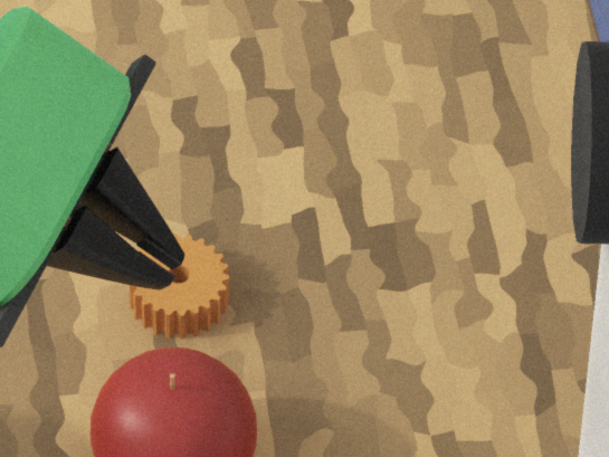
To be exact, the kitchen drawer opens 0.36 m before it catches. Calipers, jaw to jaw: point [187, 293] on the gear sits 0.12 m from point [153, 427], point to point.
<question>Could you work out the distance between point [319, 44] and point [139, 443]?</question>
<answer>~0.31 m</answer>
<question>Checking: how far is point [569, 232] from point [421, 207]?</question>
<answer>~0.08 m</answer>
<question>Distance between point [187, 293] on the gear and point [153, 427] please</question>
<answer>0.12 m</answer>
